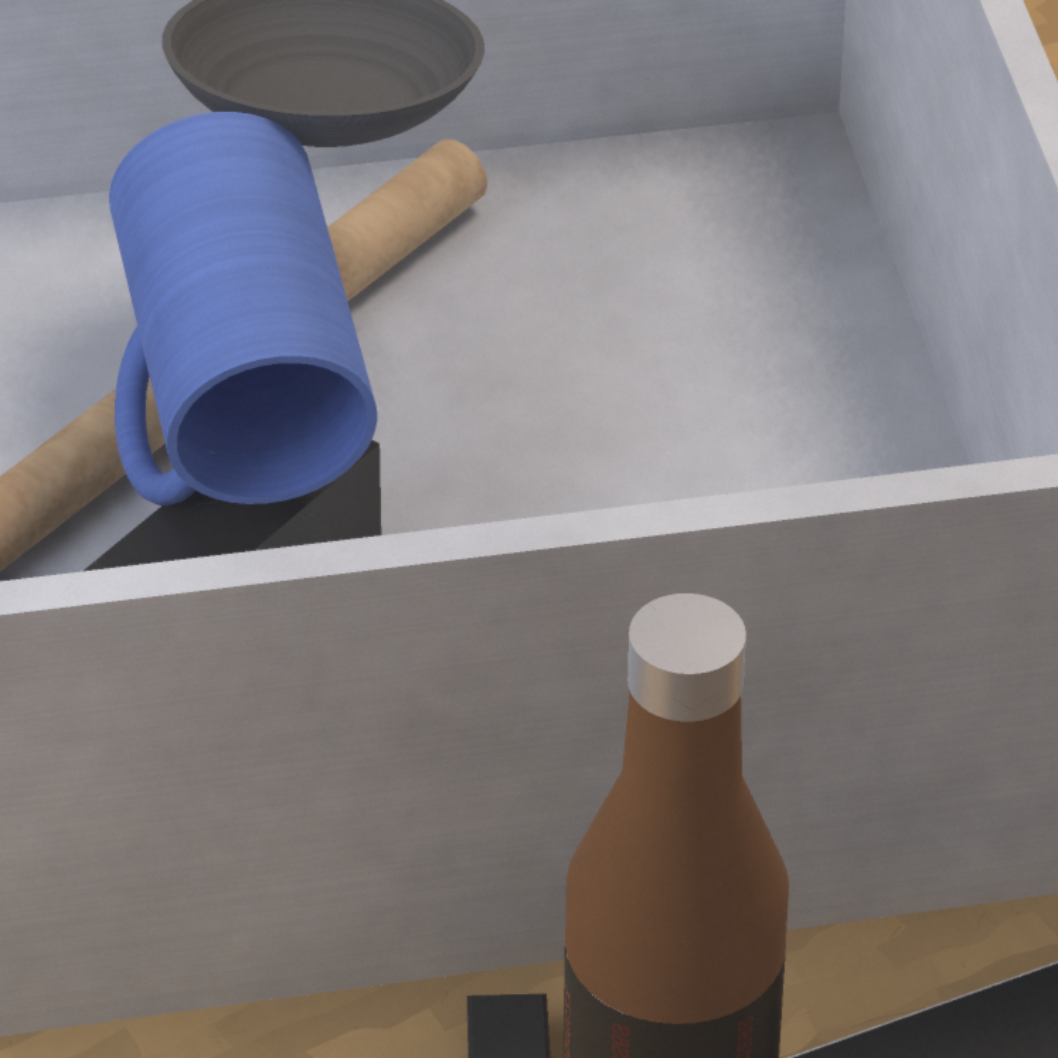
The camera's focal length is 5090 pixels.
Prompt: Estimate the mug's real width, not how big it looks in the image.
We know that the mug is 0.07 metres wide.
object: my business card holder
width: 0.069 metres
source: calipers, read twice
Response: 0.07 metres

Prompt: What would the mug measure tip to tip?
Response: 0.13 metres end to end.

